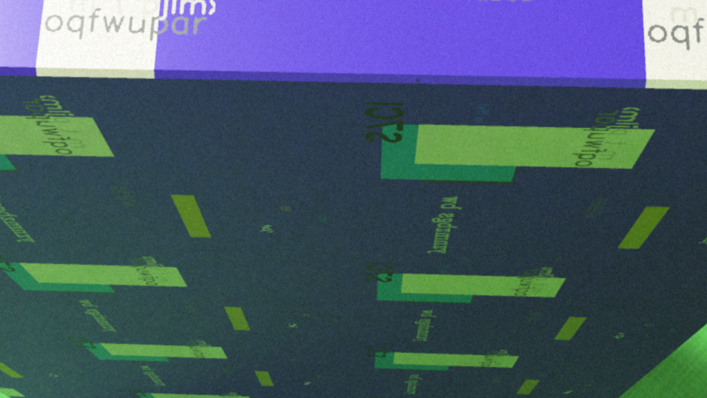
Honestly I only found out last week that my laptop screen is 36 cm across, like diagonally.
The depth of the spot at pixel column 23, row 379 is 34.8 cm.
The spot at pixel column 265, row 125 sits 15.7 cm from the camera.
